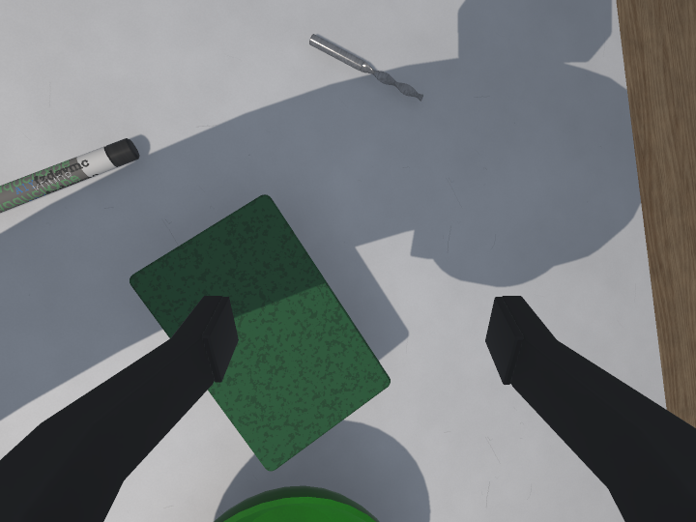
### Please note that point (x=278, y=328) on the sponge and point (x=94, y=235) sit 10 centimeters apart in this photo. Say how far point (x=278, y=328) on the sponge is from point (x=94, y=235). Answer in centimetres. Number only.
10

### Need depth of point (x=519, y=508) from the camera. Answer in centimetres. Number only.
22

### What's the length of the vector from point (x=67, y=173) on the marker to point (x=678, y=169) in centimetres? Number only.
132.5

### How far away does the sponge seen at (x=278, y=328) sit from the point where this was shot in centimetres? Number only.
16.1

